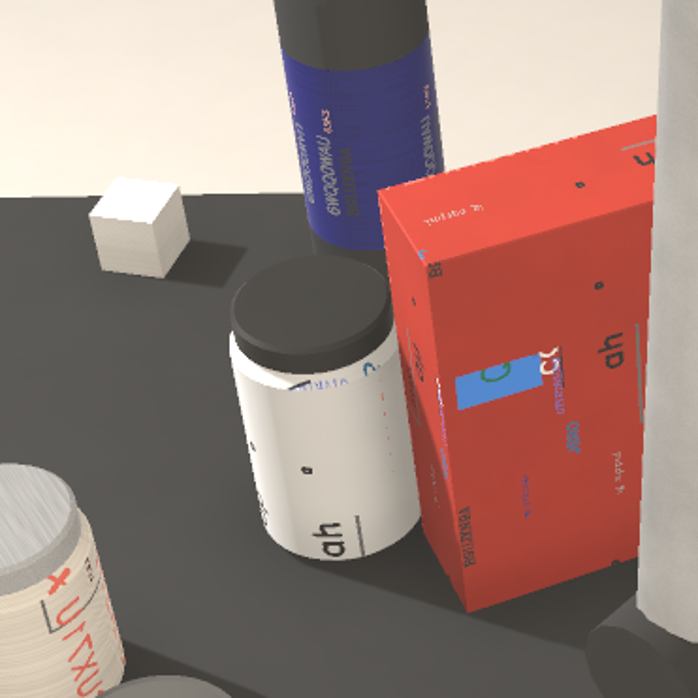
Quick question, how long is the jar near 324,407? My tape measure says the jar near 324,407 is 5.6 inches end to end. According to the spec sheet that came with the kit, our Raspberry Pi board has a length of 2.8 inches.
5.6 inches

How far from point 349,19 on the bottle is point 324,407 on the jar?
8.4 inches

